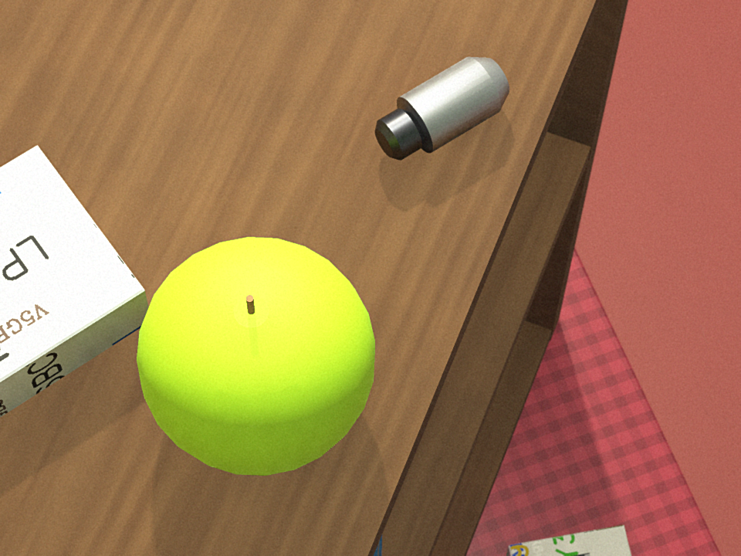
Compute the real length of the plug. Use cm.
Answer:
Looks like 5.4 centimeters.
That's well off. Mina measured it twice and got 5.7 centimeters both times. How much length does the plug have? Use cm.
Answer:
No need to estimate: it's 5.7 centimeters.
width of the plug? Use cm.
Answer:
2.5 centimeters wide.
